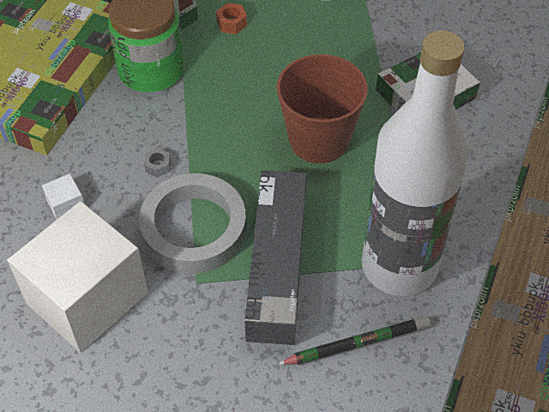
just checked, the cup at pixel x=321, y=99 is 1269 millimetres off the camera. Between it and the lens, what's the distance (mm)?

1269 millimetres

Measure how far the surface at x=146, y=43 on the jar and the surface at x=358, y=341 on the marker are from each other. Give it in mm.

478 millimetres

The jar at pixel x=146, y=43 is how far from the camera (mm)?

1242 millimetres

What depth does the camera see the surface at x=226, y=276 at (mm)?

1153 millimetres

